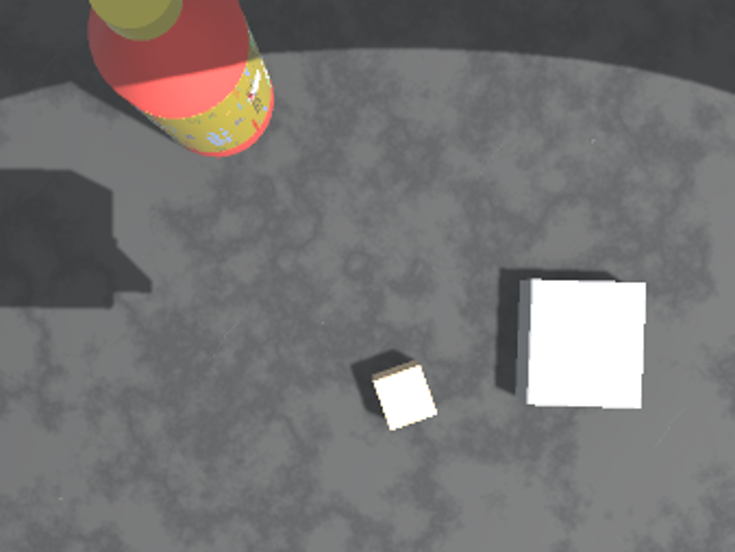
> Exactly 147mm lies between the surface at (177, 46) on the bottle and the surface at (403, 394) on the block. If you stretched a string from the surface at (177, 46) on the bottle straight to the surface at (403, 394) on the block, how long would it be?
Straight line: 147mm.
